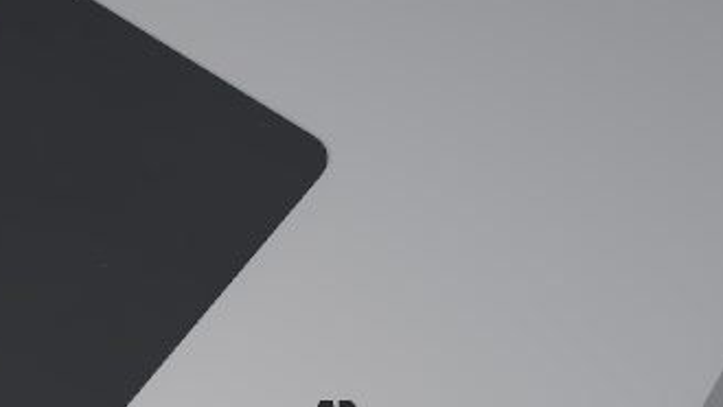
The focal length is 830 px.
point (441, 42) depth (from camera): 21 inches.
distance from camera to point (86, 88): 19 inches.
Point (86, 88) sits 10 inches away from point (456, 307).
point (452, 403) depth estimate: 17 inches.
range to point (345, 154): 20 inches.
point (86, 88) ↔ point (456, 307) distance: 10 inches.
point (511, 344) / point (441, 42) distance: 8 inches.
